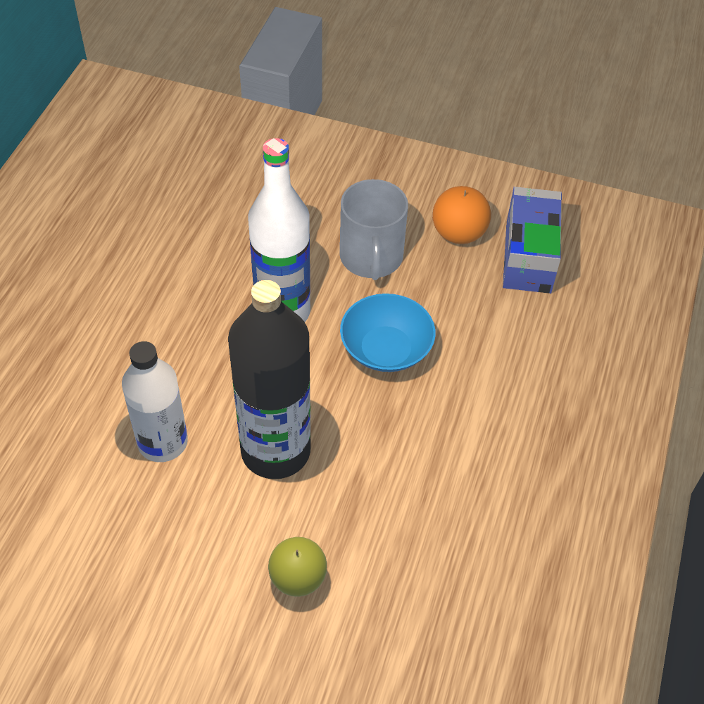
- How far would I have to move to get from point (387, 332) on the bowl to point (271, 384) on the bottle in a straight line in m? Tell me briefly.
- The distance is about 0.334 m.
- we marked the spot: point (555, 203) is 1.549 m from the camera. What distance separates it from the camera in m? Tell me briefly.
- The answer is 1.549 m.
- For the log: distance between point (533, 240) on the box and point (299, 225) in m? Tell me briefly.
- I get 0.356 m.
